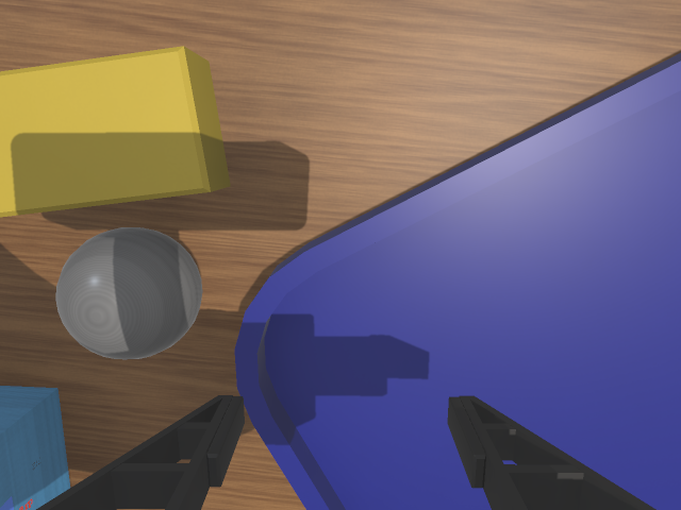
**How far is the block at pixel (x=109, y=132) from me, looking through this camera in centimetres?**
roughly 12.1 cm

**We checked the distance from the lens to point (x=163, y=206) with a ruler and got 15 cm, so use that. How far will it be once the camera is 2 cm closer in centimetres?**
13 cm

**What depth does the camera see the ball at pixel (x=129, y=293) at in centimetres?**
roughly 11.7 cm

